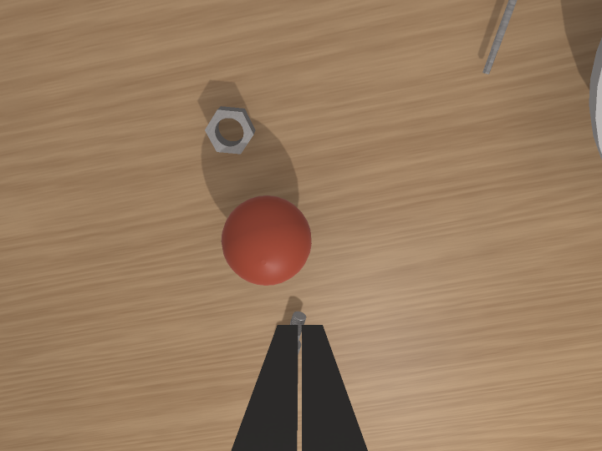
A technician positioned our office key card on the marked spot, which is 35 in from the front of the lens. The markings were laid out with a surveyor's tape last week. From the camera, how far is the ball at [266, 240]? 7.1 in.
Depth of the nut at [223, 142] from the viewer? 7.8 in.
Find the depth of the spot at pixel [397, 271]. 9.3 in.
